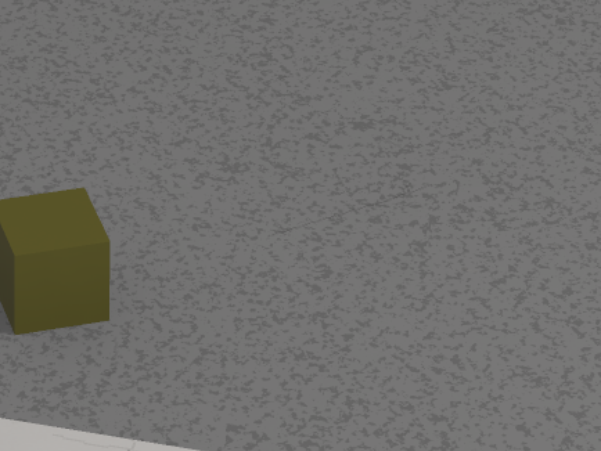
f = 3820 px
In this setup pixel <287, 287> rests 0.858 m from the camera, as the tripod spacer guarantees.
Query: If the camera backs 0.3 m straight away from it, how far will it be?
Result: 1.158 m
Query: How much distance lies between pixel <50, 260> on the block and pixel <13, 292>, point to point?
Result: About 0.012 m
